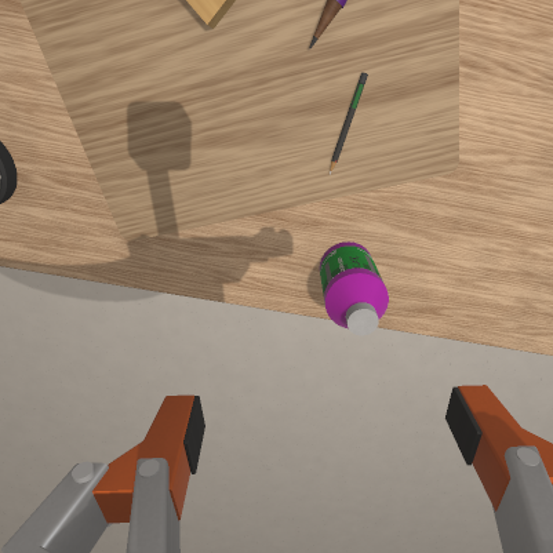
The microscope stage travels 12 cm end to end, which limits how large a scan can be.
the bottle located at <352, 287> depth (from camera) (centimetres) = 40
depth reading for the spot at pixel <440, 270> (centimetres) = 50
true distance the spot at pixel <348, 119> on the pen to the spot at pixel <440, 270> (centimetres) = 22
